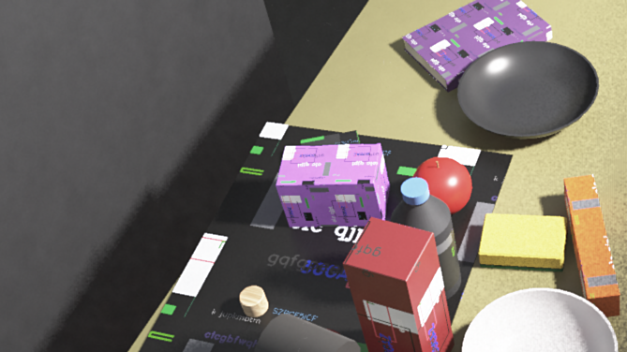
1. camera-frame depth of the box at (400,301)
I'd say 1146 millimetres.
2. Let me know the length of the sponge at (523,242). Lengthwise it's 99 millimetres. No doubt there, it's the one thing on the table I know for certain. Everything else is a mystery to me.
It's 99 millimetres long.
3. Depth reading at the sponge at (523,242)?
The depth is 1308 millimetres.
